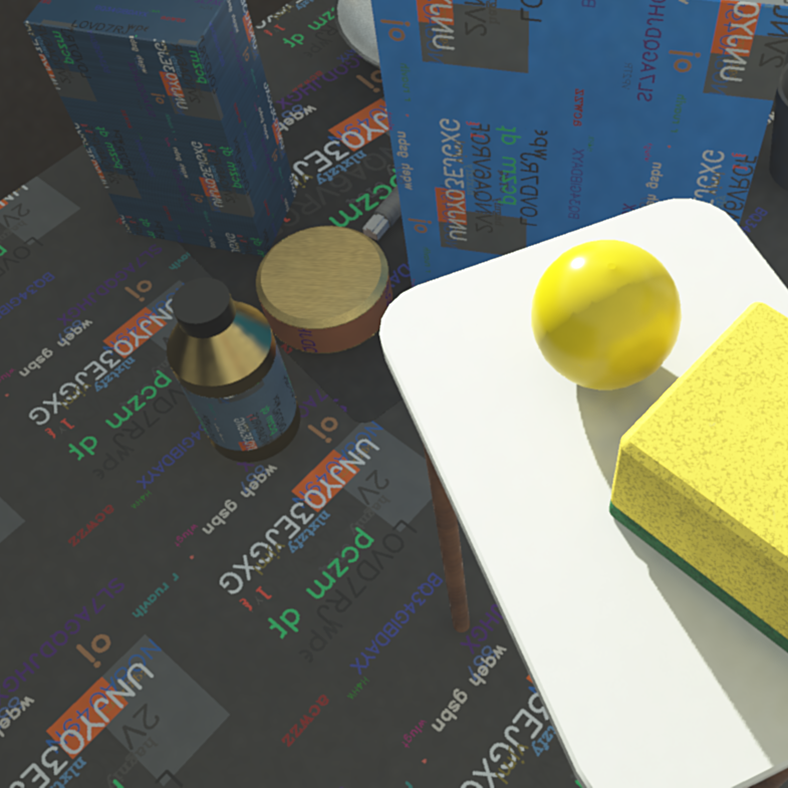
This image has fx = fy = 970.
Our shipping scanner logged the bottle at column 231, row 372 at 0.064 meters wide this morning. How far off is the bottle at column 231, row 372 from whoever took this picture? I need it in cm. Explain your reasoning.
True size = 6.4 cm (given)
Opposite edges: (184, 392), (276, 345)
Apparent size = sqrt((276 - 184)^2 + (392 - 345)^2) = 103 px
Distance from the camera = focal length * true size / apparent size = 970 * 6.4 / 103 = 60.3 cm
